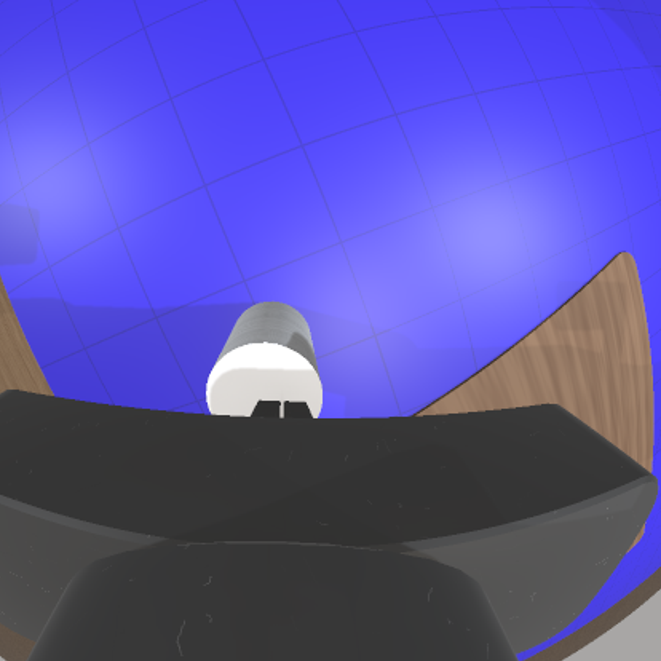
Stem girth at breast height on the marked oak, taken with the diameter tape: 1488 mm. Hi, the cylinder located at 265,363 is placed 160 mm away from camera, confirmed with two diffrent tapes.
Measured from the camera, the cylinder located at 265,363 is 160 mm away.
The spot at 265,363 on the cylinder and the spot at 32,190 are 230 mm apart.
